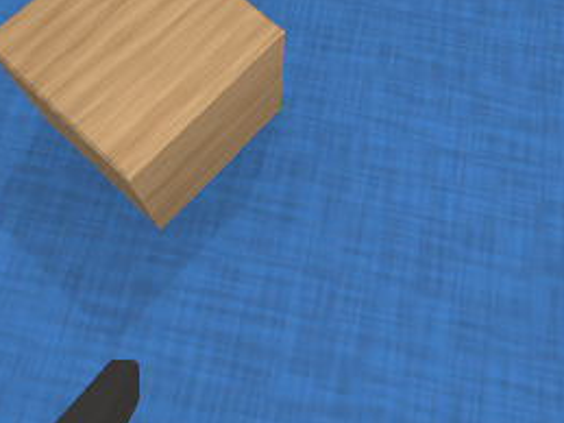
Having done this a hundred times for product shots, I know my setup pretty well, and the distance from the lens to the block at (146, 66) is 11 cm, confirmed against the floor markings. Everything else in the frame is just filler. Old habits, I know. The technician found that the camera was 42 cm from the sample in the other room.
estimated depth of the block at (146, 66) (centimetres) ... 11
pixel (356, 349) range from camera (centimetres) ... 14
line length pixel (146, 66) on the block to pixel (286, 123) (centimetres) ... 4
